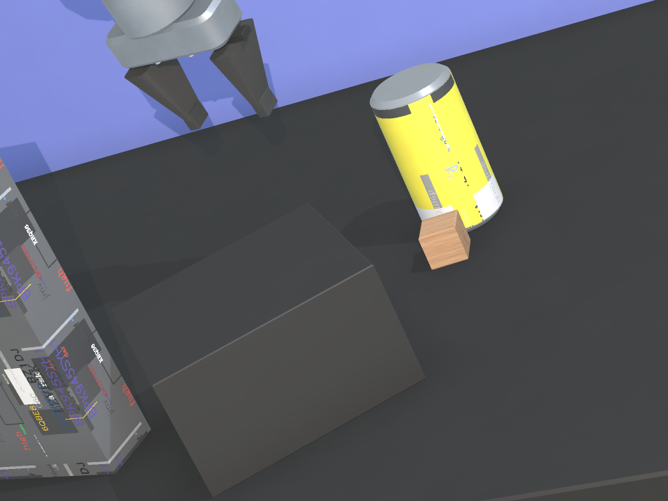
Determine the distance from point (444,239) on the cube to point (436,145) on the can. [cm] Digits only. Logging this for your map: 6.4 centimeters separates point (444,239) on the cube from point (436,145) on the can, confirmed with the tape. 6.4
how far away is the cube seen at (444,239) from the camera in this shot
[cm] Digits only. 112.1
